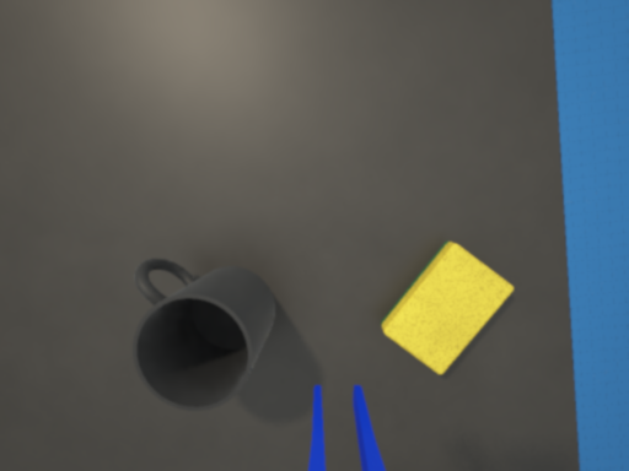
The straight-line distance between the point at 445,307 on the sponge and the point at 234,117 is 256 mm.
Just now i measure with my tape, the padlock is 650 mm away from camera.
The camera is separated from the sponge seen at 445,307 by 317 mm.
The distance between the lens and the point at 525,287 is 337 mm.
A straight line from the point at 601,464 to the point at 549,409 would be 1127 mm long.
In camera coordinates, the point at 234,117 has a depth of 335 mm.
